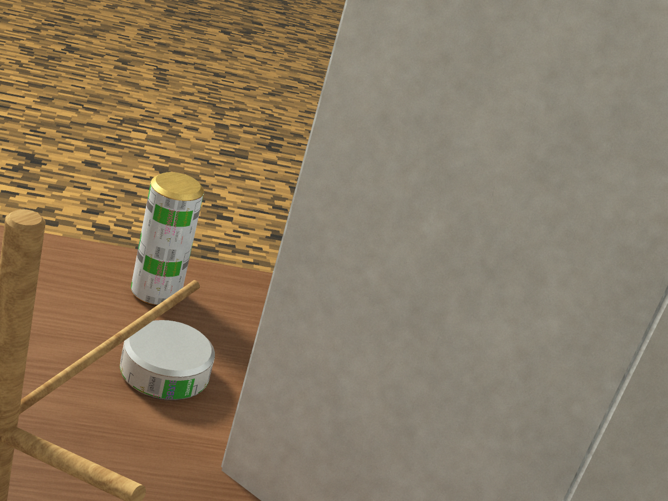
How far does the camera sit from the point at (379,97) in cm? 70.8 centimeters.
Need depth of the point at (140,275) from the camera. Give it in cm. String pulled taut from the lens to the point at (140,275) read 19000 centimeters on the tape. 19000 centimeters can't be right. It looks like about 107.5 centimeters.
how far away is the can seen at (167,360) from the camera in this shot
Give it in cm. 95.9 centimeters.
